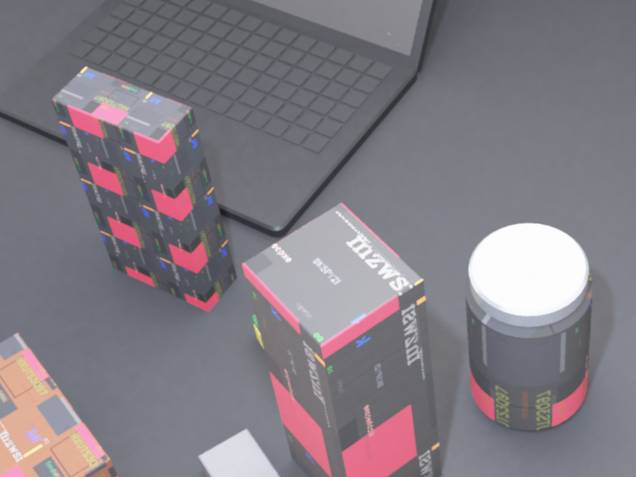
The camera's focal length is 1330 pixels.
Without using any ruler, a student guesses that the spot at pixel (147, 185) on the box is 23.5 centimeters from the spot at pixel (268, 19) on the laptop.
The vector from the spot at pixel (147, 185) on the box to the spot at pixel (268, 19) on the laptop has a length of 32.3 centimeters.
